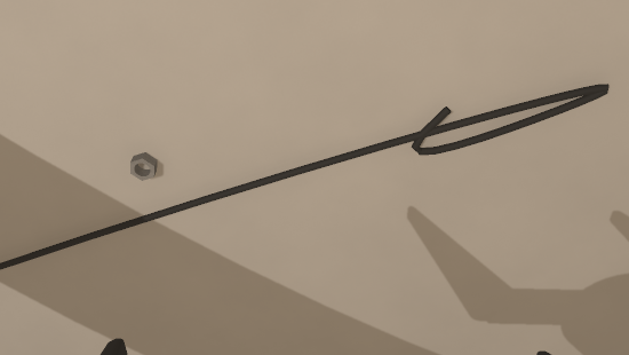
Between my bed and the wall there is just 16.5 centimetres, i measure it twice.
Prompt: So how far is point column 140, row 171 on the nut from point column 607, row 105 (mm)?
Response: 250 millimetres

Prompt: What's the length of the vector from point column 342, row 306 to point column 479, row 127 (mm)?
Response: 152 millimetres

